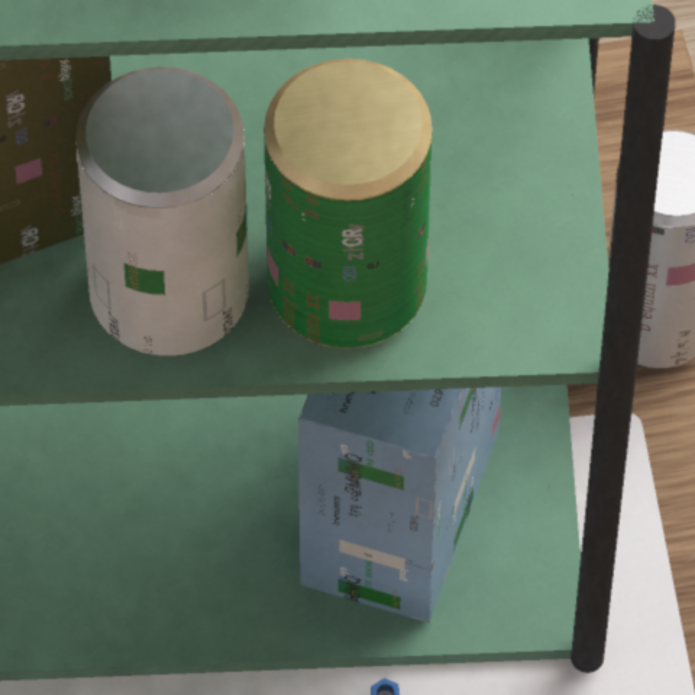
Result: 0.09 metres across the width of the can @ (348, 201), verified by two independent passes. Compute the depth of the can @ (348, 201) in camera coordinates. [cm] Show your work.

Real size = 9.0 cm (as stated)
Edges: (265, 204), (429, 204)
Size in the image = 429 - 265 = 164 px
Focal length ≈ 4560 px
Distance from the camera = focal length × real size / size in the image = 4560 × 9.0 / 164 = 250.2 cm
